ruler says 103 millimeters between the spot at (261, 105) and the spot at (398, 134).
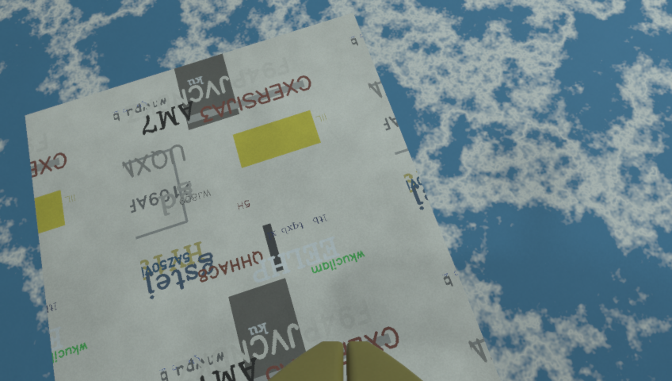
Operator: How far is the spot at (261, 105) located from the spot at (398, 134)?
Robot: 103 millimeters
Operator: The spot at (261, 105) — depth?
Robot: 310 millimeters
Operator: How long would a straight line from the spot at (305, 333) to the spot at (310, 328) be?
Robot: 4 millimeters
